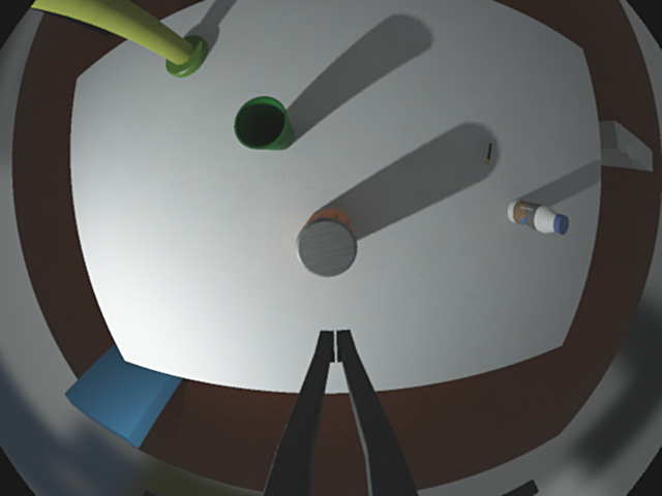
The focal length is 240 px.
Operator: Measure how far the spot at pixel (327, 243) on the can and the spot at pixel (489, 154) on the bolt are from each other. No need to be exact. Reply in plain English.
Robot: ~32 centimeters
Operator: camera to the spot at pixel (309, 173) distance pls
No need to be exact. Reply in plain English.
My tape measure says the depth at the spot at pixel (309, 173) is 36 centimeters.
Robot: I'll go with the given 36 centimeters.
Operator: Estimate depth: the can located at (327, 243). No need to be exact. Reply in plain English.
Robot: The camera is 28 centimeters from the can located at (327, 243).
